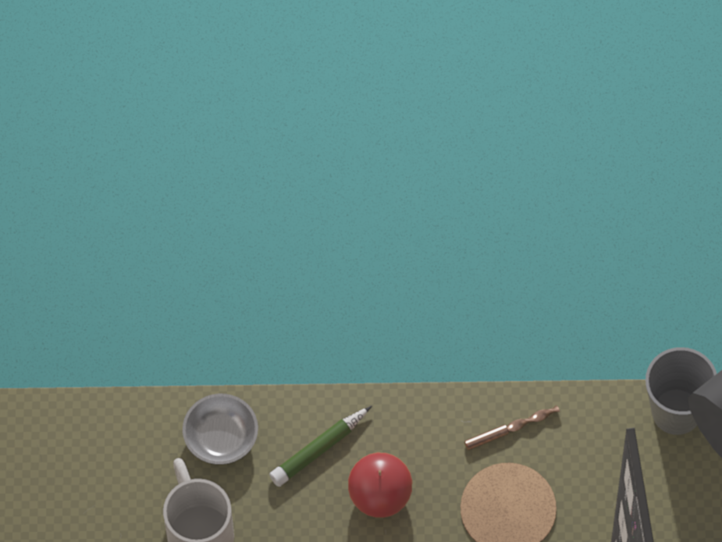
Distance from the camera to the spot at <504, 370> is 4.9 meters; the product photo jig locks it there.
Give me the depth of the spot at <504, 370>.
4.9 meters

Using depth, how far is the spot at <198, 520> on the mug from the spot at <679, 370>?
0.52 meters

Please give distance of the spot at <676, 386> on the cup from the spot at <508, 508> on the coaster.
0.22 meters

